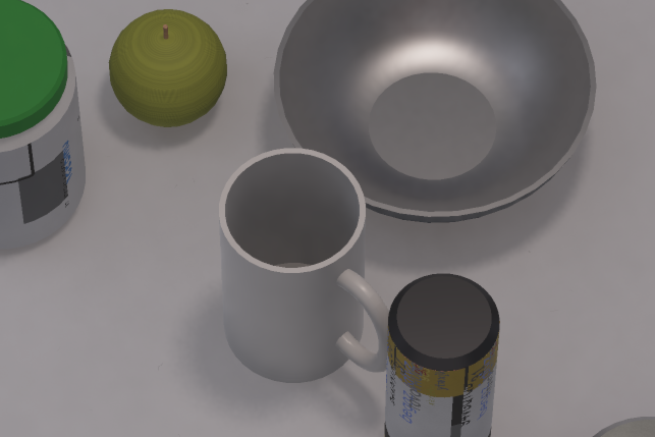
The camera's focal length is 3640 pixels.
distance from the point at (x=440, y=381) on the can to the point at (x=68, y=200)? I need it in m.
It's about 0.26 metres.
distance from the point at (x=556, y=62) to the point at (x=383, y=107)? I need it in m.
Roughly 0.1 metres in a straight line.
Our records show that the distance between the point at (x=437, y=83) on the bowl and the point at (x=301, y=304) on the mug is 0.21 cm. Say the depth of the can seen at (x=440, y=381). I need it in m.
Its depth is about 1.73 metres.
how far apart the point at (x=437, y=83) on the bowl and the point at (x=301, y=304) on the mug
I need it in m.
About 0.21 metres, going by the photo. Is 0.21 cm a typo?
